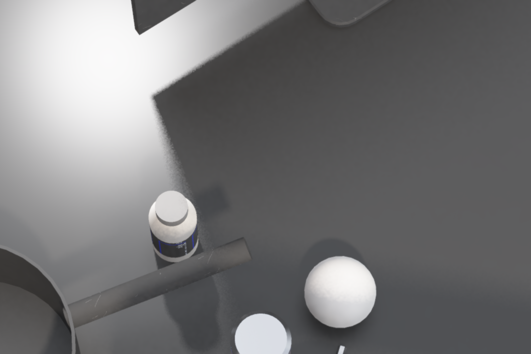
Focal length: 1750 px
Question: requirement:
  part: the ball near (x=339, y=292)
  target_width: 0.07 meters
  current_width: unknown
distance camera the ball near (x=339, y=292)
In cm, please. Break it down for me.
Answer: Real size ≈ 6.6 cm
Edge pixels: (304, 292), (375, 292)
Size in pixels = 375 - 304 = 71 px
Depth = focal length × real size / size in pixels = 1750 × 6.6 / 71 = 162.7 cm
